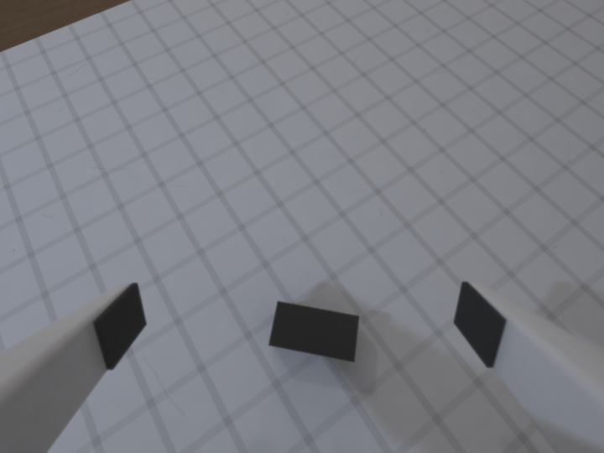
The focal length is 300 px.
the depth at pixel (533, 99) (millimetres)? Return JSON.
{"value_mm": 215}
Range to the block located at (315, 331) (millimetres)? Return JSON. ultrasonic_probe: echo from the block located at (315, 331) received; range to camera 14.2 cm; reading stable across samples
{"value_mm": 142}
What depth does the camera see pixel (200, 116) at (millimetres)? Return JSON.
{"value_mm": 216}
